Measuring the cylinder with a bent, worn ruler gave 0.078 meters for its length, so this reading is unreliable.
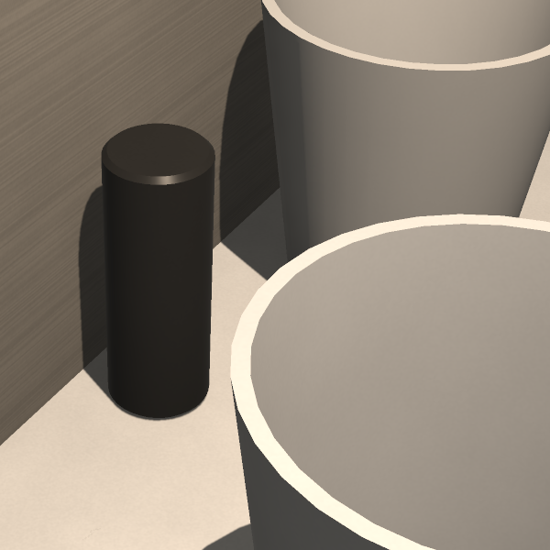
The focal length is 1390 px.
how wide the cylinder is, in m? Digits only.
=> 0.025
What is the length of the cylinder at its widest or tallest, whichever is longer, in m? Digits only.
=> 0.073
